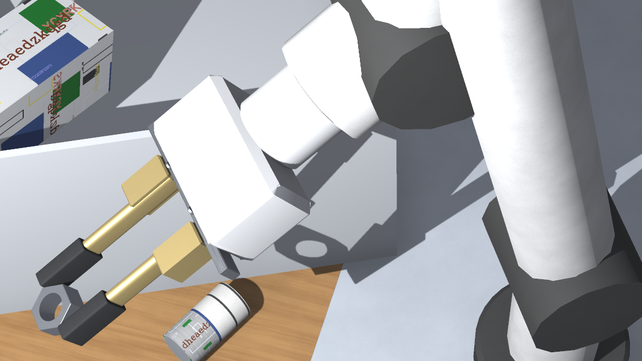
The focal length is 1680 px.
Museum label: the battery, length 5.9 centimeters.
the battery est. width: 2.9 centimeters.
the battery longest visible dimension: 5.9 centimeters.
